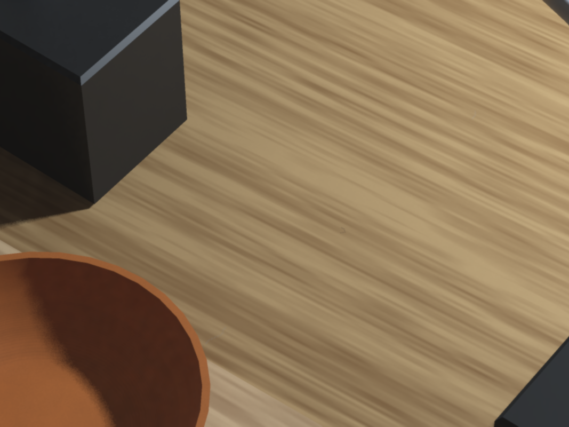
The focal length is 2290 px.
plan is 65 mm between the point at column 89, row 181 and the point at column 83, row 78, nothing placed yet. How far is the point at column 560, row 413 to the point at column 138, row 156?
221 mm.
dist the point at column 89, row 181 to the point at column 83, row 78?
57 mm.
